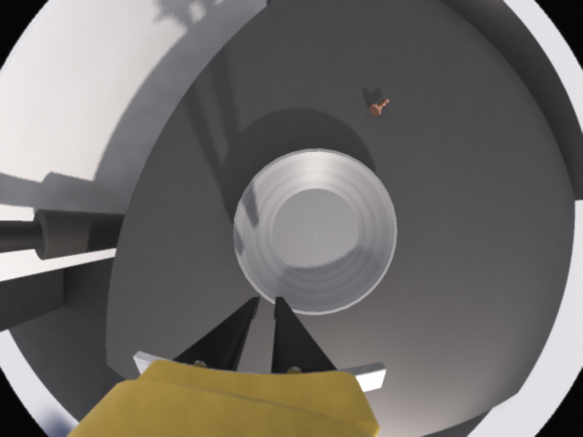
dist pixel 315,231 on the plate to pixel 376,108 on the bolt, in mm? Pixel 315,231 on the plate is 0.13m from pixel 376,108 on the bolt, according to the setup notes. It's 130 millimetres, as stated.
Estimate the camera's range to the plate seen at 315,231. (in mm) It's 164 millimetres away.
